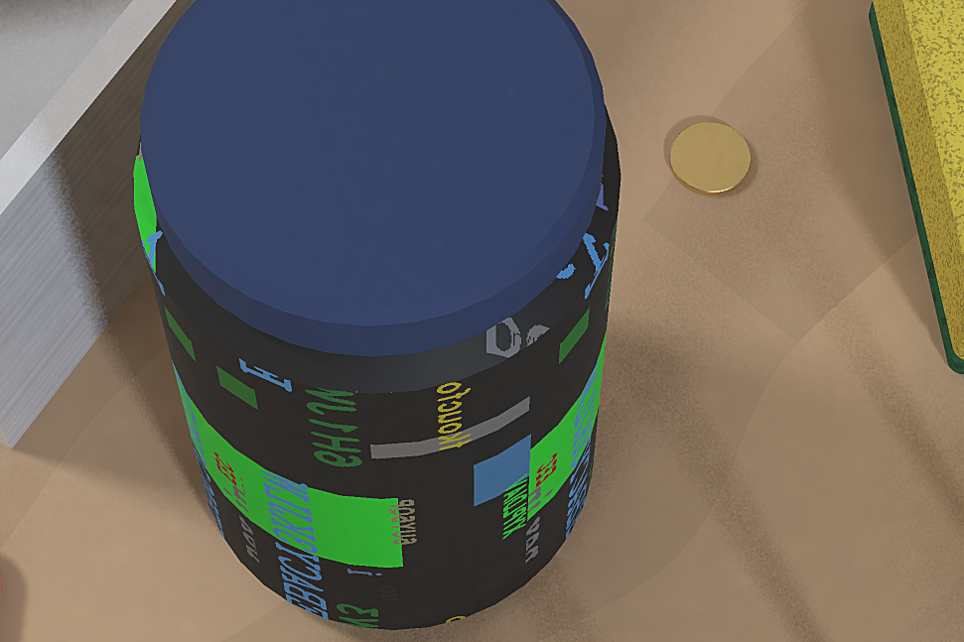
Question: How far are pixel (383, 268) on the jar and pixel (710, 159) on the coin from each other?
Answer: ~0.182 m

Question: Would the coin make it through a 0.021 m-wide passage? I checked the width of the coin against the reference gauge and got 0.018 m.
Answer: yes

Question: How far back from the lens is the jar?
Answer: The depth is 0.392 m.

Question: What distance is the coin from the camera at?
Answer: Depth: 0.562 m.

